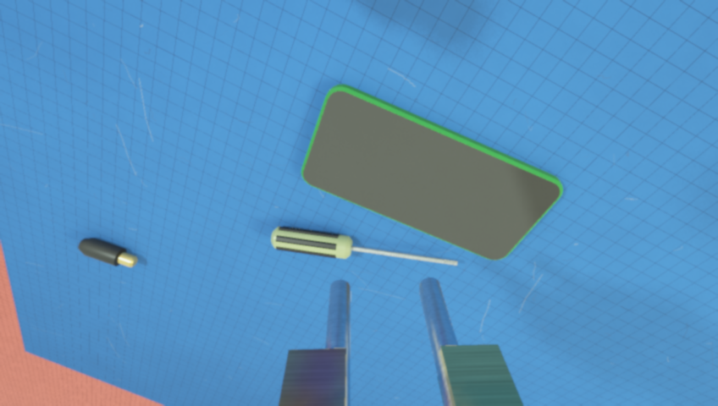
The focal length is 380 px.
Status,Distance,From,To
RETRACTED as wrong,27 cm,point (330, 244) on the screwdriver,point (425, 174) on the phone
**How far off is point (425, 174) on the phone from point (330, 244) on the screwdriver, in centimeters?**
~9 centimeters.

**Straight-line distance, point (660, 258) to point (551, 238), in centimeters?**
~7.3 centimeters.

